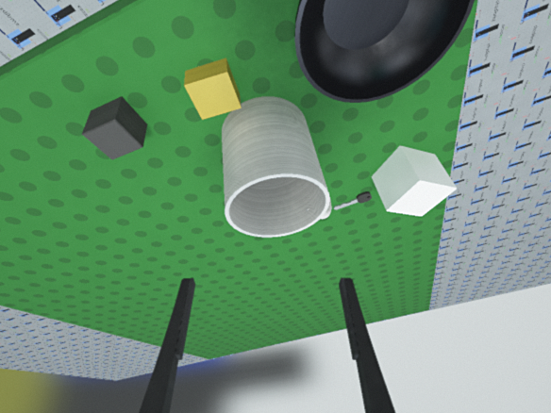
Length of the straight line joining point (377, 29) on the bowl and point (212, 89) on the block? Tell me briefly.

About 5.3 inches.

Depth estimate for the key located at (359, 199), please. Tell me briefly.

It's roughly 16.4 inches from the lens.

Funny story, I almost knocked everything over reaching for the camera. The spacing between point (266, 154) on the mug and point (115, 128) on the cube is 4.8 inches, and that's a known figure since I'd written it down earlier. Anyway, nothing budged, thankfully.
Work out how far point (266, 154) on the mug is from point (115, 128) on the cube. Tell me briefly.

4.8 inches, as you mentioned.

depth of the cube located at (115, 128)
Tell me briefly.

9.3 inches.

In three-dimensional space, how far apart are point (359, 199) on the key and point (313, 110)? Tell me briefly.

6.6 inches

